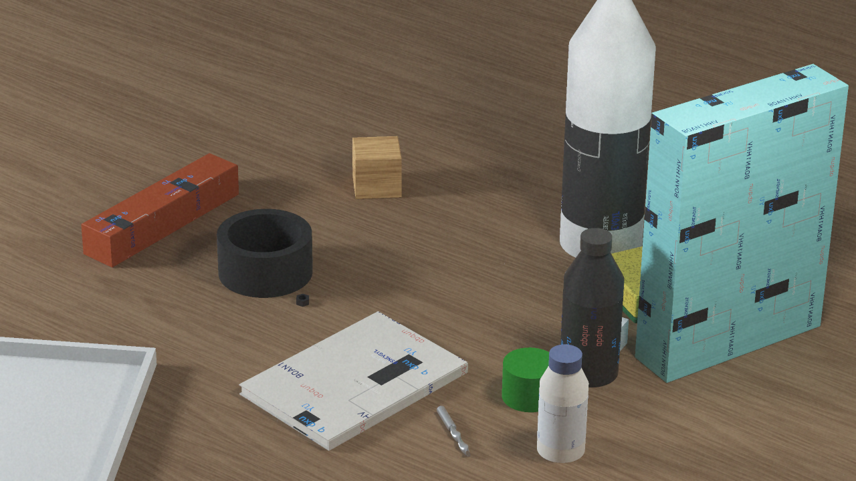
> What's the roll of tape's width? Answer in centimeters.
About 10 cm.
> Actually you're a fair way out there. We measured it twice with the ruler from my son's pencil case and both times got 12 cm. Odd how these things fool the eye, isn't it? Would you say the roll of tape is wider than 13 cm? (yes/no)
no
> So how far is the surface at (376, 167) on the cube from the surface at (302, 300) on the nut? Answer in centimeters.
29 cm
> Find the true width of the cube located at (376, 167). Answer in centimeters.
7 cm wide.
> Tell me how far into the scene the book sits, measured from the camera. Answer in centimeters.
The camera is 284 cm from the book.
